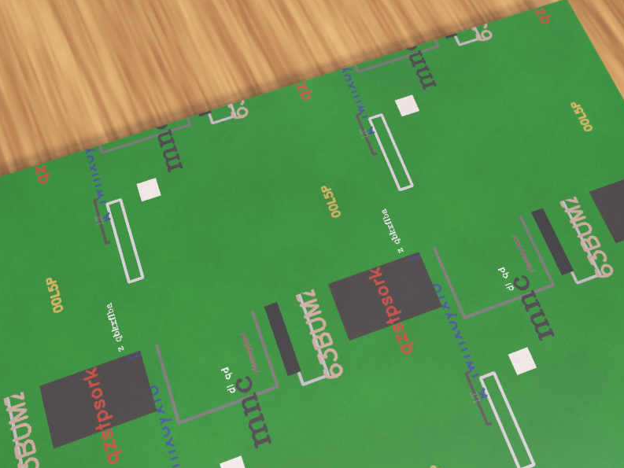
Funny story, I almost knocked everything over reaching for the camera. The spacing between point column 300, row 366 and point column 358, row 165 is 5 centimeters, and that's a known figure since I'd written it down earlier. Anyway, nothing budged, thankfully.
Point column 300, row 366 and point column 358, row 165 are 5 centimeters apart.
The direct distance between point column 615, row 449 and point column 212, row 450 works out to 8.6 centimeters.
